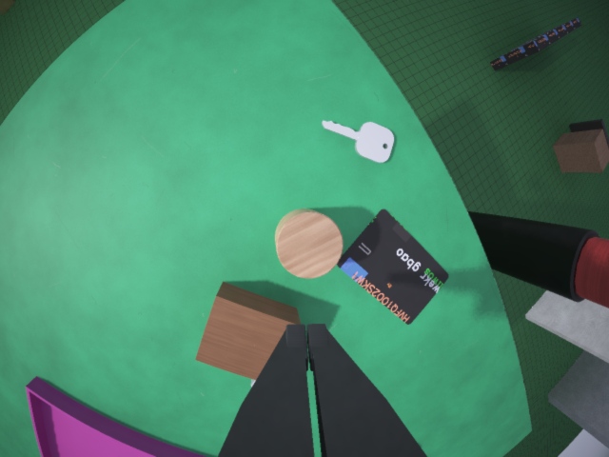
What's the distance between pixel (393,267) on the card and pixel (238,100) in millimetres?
Somewhere around 165 mm.
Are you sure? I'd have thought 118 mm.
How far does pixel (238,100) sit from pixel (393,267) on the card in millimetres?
Somewhere around 165 mm.
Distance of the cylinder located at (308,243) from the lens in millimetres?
It's 168 mm away.
